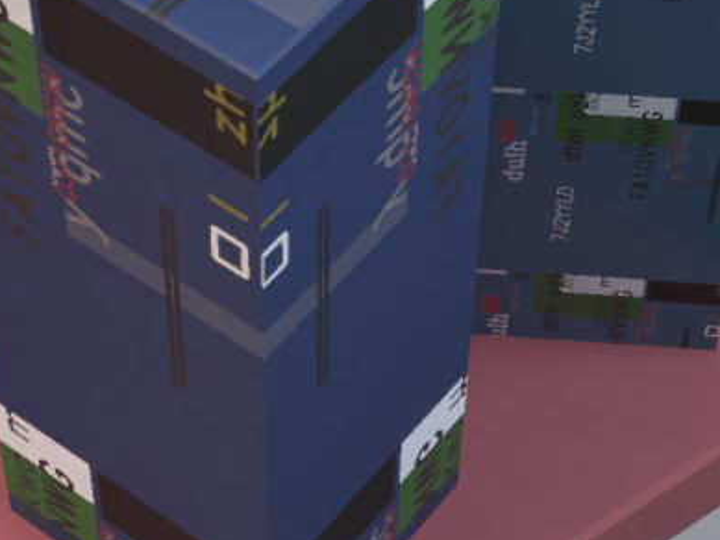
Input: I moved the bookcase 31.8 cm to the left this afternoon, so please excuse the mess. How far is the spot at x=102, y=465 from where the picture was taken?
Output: 51.9 cm
